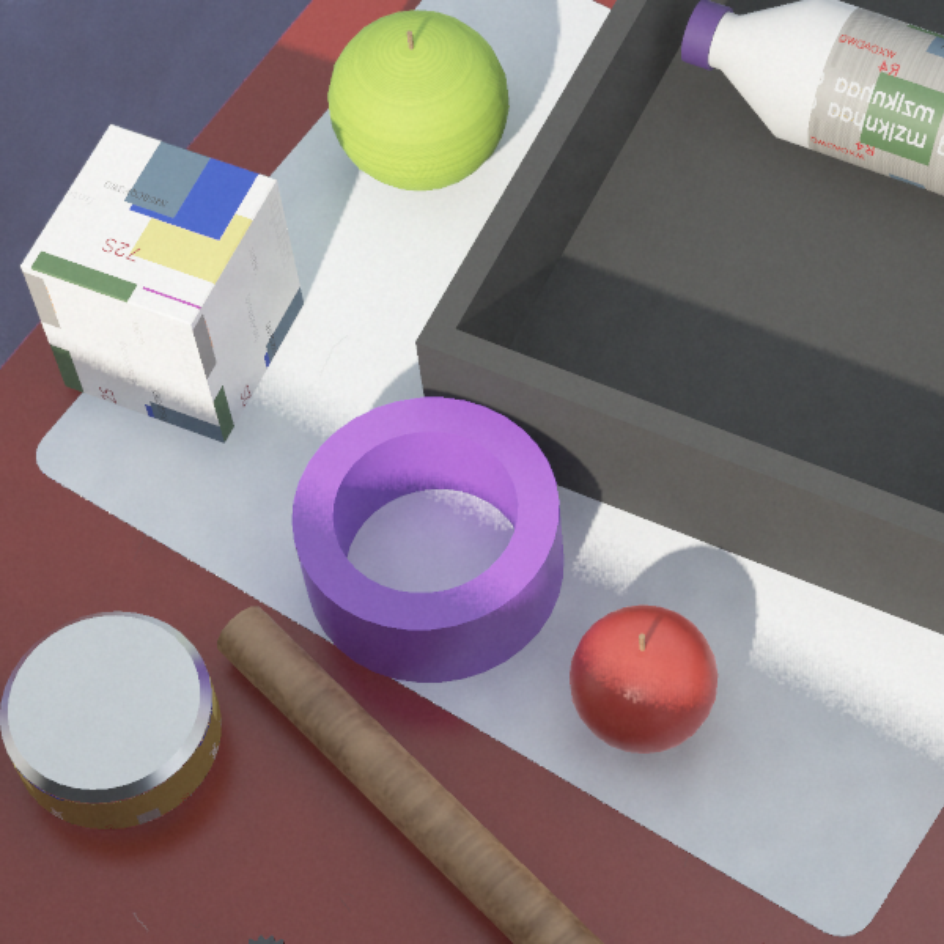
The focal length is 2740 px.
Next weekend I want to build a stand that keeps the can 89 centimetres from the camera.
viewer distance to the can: 109.2 centimetres
